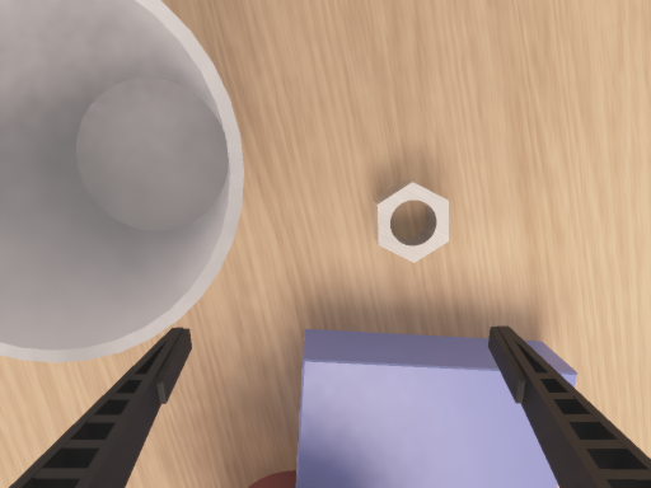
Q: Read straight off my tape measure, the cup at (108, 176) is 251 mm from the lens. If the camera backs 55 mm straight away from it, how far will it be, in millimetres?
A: 306 mm.
